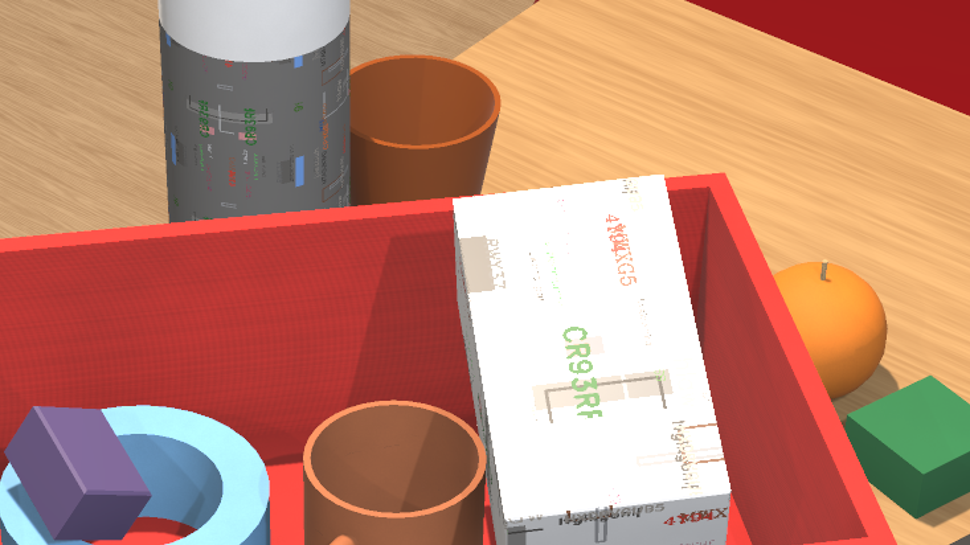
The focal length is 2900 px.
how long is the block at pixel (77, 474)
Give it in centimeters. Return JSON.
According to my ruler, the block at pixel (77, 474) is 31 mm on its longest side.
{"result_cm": 3.1}

